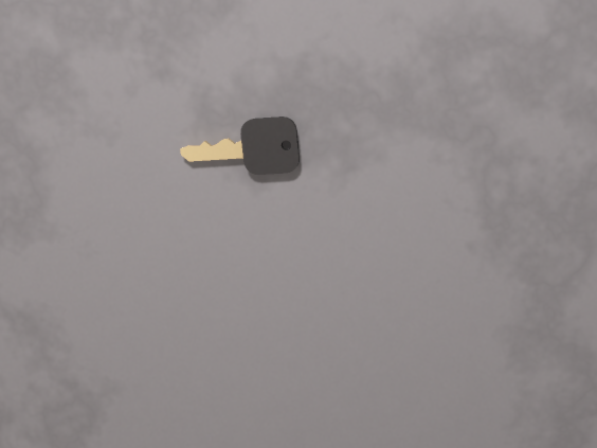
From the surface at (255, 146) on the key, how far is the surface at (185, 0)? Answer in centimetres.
~6.1 centimeters.

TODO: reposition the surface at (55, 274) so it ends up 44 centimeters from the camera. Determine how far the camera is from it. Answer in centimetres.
~30.7 centimeters.

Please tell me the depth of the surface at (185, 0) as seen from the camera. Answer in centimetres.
~27 centimeters.

